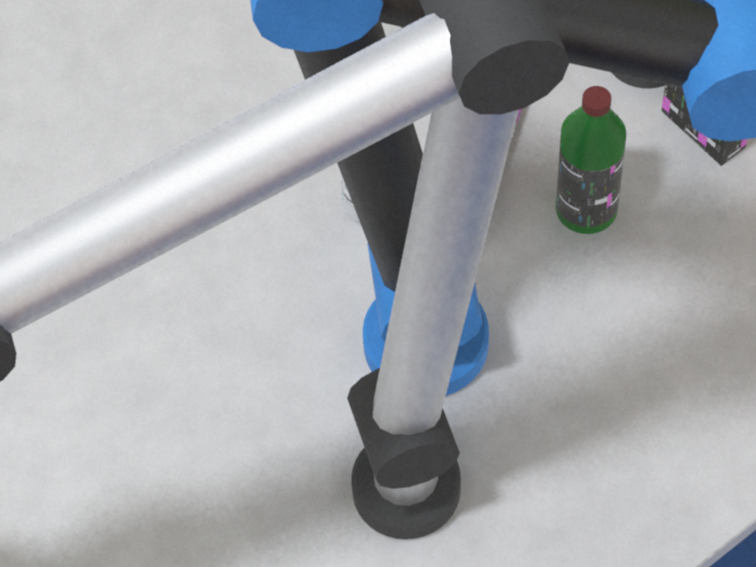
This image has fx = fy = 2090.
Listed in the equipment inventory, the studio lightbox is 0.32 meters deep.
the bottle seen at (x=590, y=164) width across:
0.07 meters
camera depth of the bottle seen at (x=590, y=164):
2.18 meters
